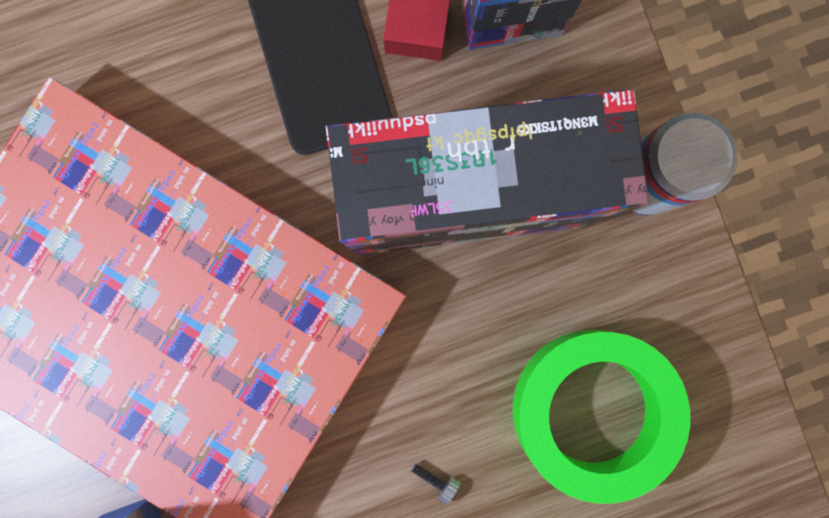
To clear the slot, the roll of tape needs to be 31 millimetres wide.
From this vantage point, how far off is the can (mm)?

633

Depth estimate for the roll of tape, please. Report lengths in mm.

723

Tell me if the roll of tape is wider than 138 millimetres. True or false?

false

